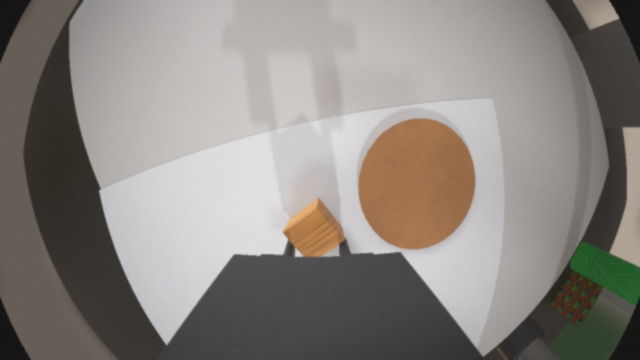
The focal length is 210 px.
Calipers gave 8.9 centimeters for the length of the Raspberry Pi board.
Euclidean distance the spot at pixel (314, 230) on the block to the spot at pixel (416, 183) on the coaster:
8.2 centimeters.
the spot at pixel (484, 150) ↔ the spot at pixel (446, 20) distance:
12.6 centimeters.
